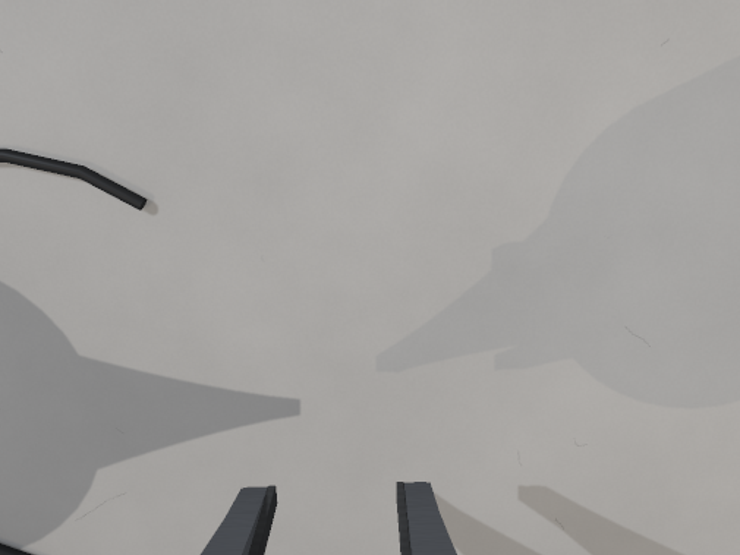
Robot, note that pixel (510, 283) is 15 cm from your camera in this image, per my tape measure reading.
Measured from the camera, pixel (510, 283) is 15 cm away.
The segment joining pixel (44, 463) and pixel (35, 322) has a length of 5 cm.
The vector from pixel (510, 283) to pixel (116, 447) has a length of 13 cm.
